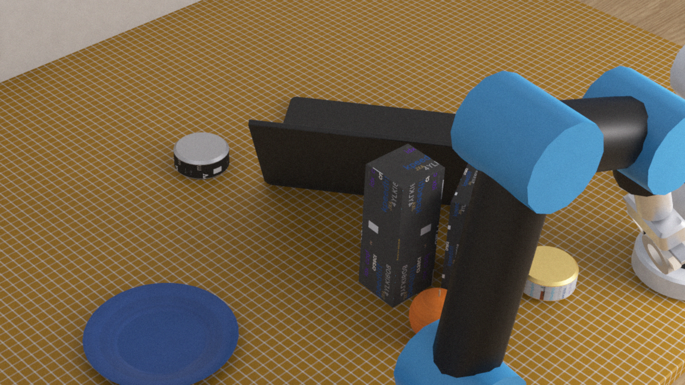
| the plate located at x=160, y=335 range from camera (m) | 1.56 |
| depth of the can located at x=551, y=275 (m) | 1.64 |
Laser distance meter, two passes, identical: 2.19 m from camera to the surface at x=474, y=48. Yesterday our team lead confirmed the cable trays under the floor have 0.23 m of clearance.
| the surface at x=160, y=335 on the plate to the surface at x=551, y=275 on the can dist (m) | 0.53 |
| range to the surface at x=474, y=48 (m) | 2.19 |
